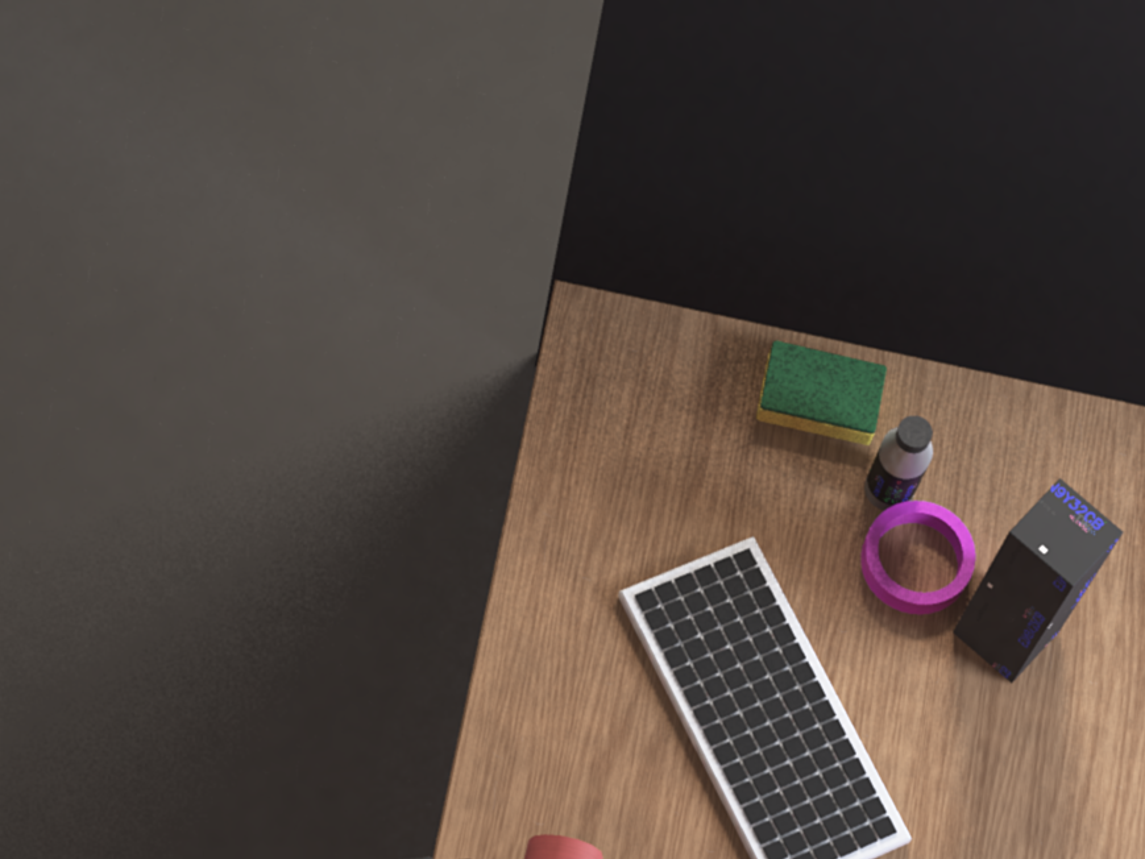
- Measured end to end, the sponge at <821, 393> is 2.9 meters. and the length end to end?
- I think there's been a mix-up: it looks like 0.11 meters, not 2.9 meters.
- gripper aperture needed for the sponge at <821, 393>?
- My estimate is 0.07 meters.
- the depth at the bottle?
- I'd say 2.73 meters.
